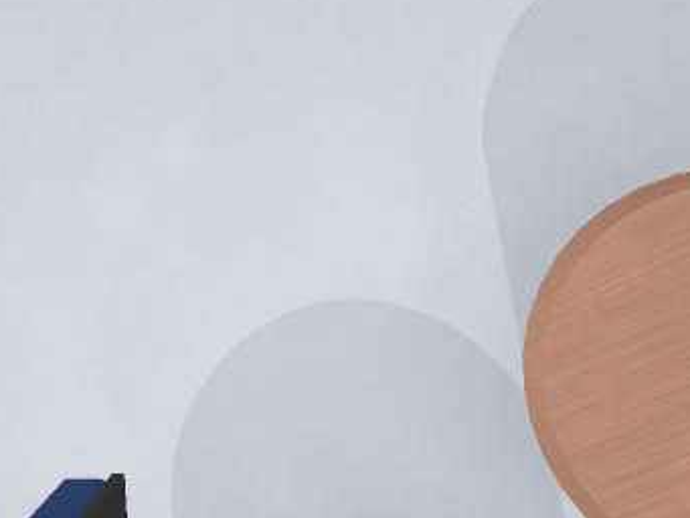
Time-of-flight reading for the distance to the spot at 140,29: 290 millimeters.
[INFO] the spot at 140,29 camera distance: 290 millimeters.
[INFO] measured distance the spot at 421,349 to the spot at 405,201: 53 millimeters.
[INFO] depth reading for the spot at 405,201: 255 millimeters.
